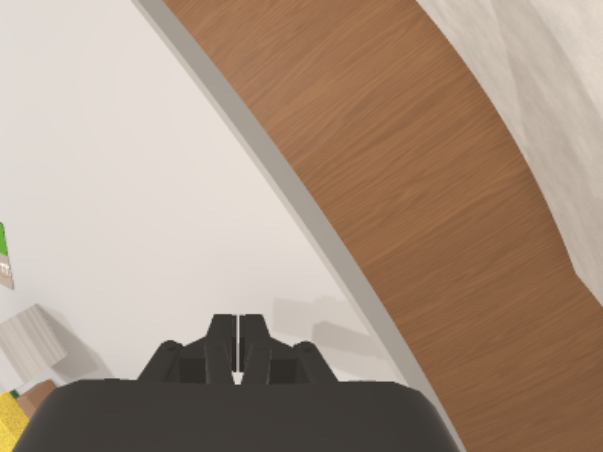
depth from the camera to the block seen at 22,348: 192 millimeters
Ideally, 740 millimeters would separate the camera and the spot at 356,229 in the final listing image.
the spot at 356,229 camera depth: 796 millimeters
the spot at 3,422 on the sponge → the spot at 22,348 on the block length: 149 millimeters
